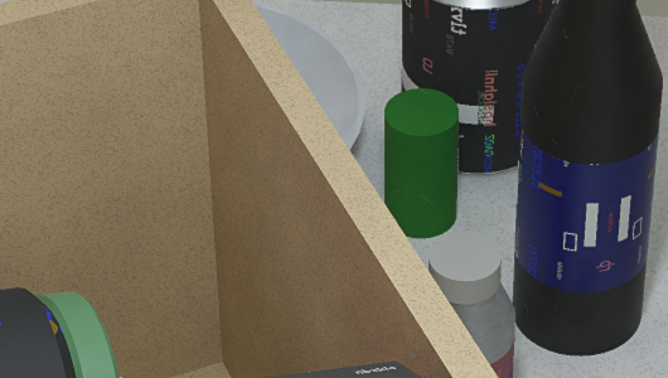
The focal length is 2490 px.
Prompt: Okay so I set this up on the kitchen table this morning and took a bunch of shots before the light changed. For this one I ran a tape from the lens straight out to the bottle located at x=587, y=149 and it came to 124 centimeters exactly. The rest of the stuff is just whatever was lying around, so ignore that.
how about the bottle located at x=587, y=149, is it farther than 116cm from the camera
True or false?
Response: true

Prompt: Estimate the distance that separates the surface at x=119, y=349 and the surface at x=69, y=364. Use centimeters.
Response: around 32.6cm

